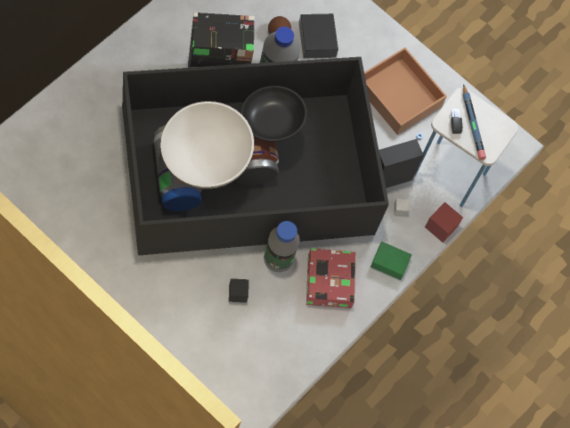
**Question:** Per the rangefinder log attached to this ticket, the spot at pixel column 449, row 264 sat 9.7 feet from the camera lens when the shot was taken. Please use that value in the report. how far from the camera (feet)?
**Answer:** 9.7 feet.

